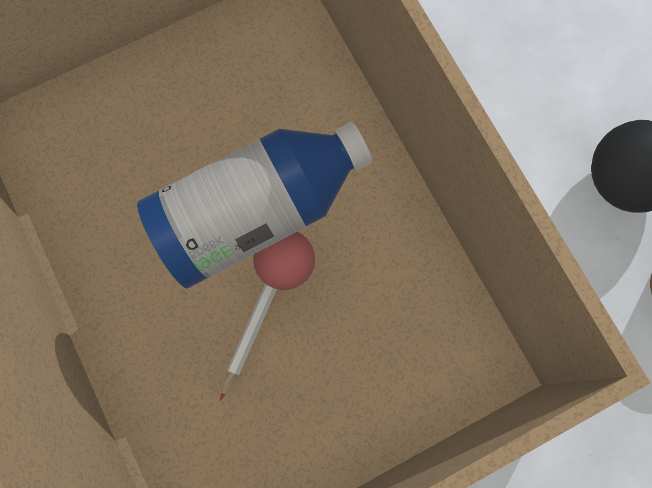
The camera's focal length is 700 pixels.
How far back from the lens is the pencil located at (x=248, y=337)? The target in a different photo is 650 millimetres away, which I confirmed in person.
The pencil located at (x=248, y=337) sits 501 millimetres from the camera.
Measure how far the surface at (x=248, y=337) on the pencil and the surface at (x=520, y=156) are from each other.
The straight-line distance between the surface at (x=248, y=337) on the pencil and the surface at (x=520, y=156) is 248 millimetres.
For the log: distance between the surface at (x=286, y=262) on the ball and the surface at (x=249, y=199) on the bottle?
The direct distance between the surface at (x=286, y=262) on the ball and the surface at (x=249, y=199) on the bottle works out to 61 millimetres.
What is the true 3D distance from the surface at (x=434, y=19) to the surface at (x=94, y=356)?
The distance from the surface at (x=434, y=19) to the surface at (x=94, y=356) is 369 millimetres.
